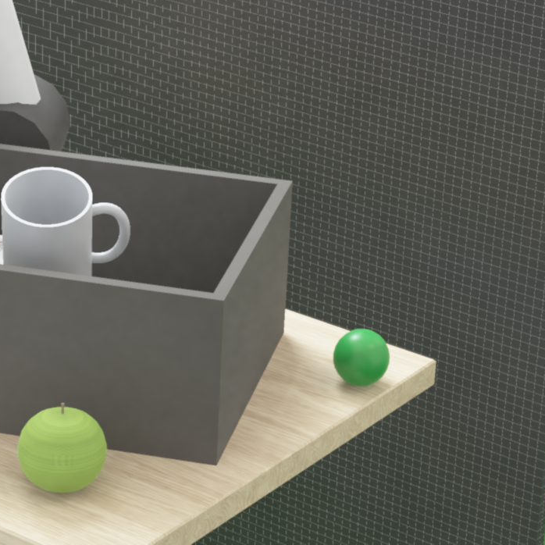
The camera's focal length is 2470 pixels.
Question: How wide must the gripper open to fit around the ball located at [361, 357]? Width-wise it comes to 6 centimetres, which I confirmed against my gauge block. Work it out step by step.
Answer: Physical span = 6.0 cm (from the question)
So the width is 6.0 cm.
